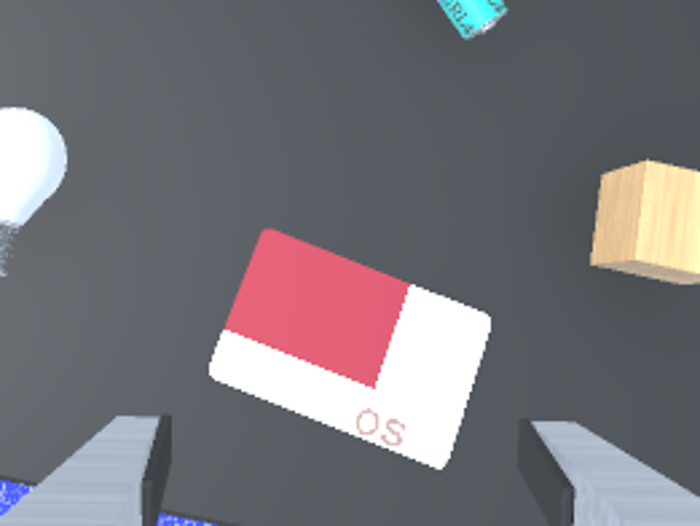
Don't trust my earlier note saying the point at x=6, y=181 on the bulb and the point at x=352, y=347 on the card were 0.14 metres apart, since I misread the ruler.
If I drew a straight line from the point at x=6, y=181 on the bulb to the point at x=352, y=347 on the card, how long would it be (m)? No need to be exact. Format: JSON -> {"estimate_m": 0.13}
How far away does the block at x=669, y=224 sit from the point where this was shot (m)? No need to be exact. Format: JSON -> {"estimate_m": 0.28}
